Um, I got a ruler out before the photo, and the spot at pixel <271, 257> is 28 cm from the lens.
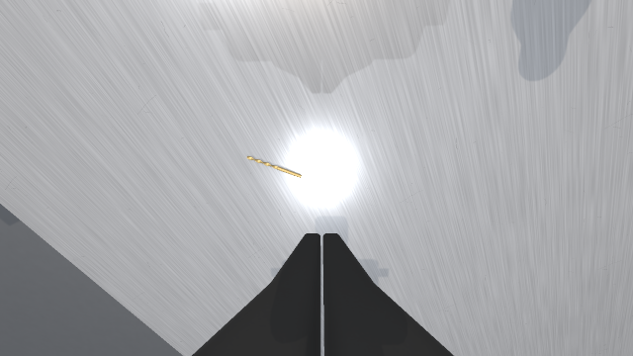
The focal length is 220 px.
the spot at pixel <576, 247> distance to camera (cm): 26.4
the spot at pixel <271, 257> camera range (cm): 28
